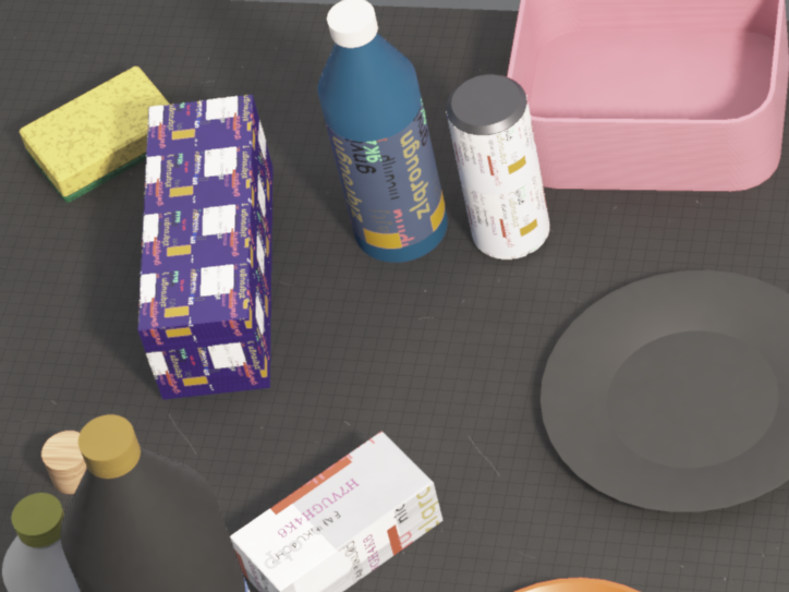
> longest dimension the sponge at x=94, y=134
~0.1 meters
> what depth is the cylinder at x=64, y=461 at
~1.9 meters
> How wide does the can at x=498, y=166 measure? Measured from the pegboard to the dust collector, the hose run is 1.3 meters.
~0.05 meters
